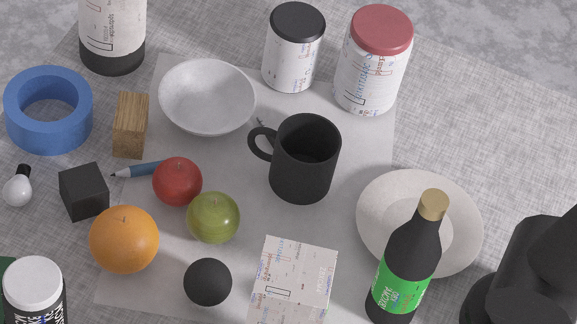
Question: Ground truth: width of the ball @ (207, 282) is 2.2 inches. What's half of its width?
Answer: 1.1 inches

